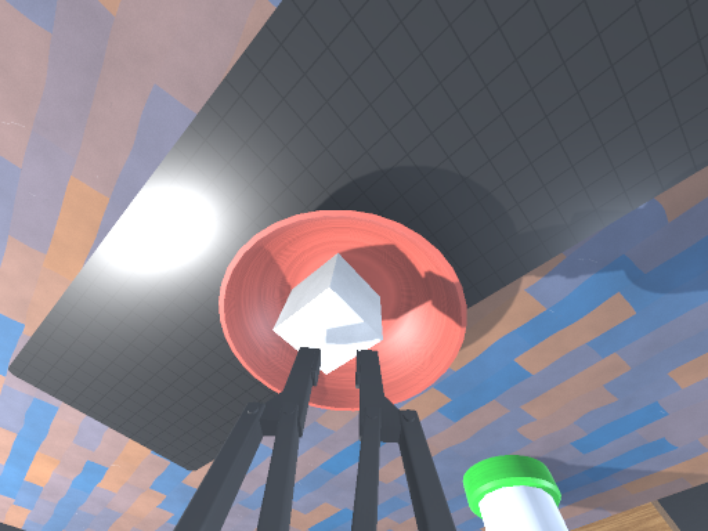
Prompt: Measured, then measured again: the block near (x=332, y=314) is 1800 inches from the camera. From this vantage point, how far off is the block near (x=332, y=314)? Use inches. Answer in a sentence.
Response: Roughly 5.9 inches. The 1800 inches figure must have the wrong number or unit.

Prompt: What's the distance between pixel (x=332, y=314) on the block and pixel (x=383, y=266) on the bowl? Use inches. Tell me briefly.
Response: Around 2.1 inches, point to point.

